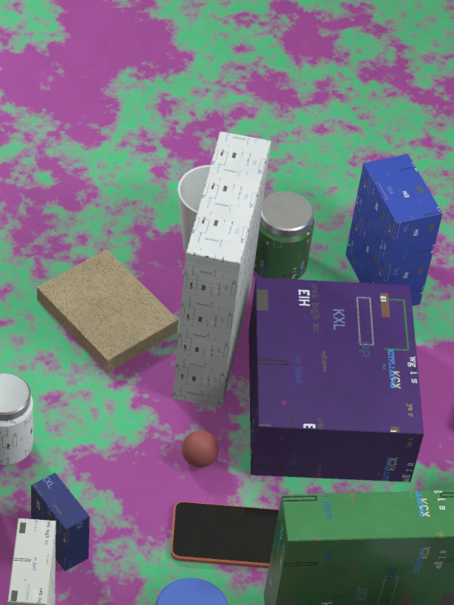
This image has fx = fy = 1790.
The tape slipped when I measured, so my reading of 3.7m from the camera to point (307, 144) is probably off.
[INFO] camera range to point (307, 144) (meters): 2.42
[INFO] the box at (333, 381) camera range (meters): 2.04
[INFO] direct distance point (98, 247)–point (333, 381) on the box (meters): 0.4
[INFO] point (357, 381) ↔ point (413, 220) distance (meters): 0.21
